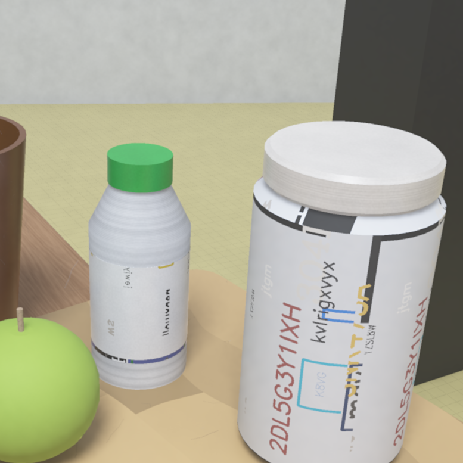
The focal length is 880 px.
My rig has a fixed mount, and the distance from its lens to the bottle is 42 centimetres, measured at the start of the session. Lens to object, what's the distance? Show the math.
Depth ≈ 42.0 cm, as given
Answer: 42.0 cm
